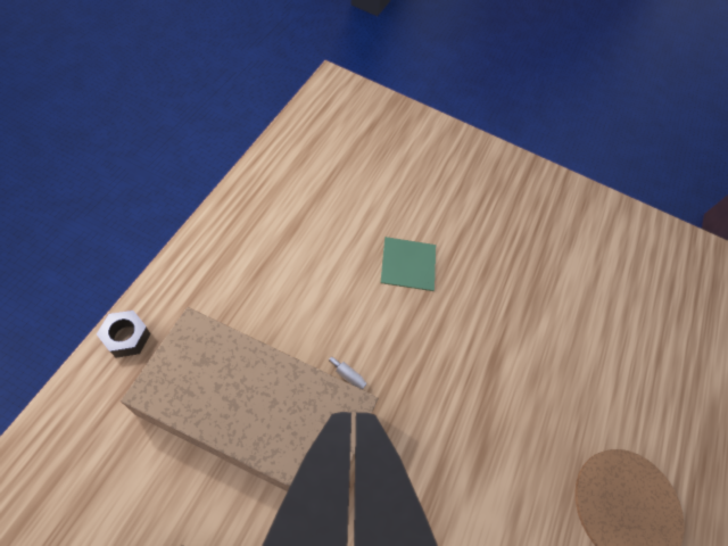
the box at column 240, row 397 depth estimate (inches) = 14
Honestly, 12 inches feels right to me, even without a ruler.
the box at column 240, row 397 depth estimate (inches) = 14
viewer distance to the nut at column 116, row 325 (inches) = 16
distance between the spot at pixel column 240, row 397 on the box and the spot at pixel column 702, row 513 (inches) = 15
